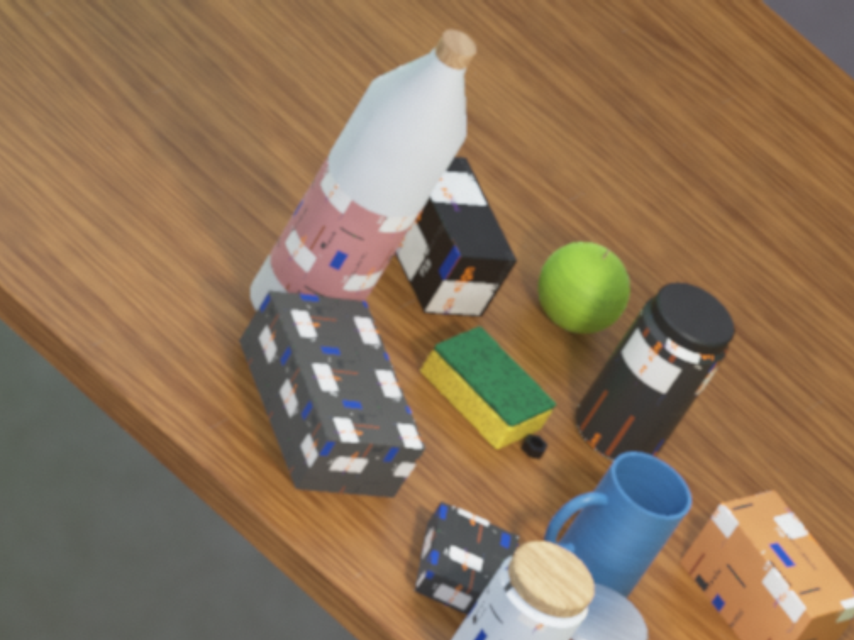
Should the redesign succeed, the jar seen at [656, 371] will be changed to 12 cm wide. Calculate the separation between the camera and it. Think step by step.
Real size ≈ 7.8 cm
Edge pixels: (615, 348), (693, 399)
Apparent size = sqrt((693 - 615)^2 + (399 - 348)^2) = 93 px
Focal length ≈ 5090 px
Depth = focal length * real size / apparent size = 5090 * 7.8 / 93 = 426.9 cm
